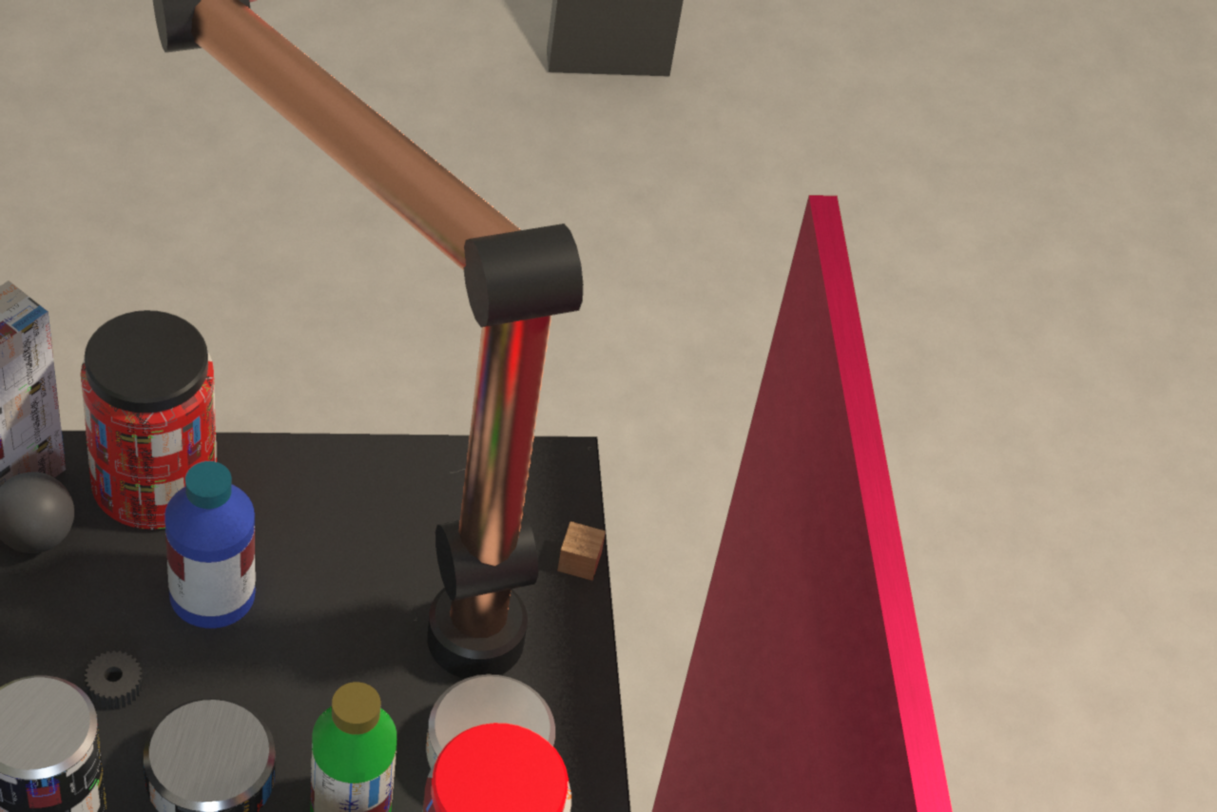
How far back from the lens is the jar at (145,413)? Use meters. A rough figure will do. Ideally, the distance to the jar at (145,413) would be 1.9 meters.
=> 1.6 meters
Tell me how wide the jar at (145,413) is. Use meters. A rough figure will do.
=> 0.1 meters
